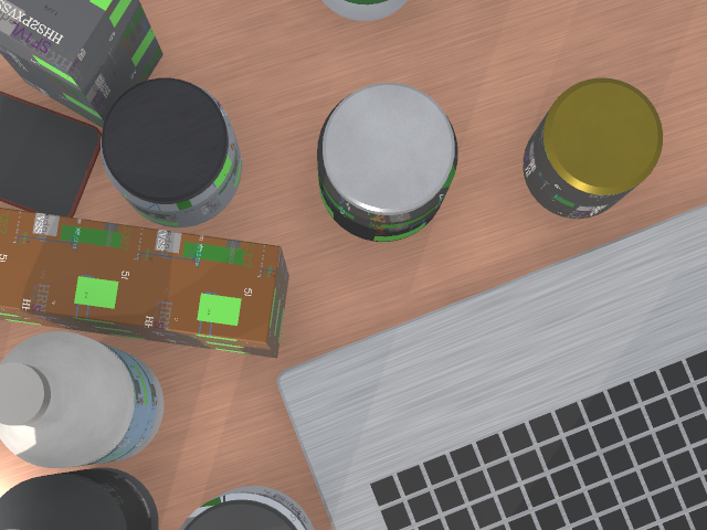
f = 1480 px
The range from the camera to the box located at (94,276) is 848 millimetres.
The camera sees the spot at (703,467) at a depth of 989 millimetres.
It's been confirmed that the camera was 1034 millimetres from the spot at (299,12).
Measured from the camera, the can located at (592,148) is 914 millimetres away.
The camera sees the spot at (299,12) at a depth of 1034 millimetres.
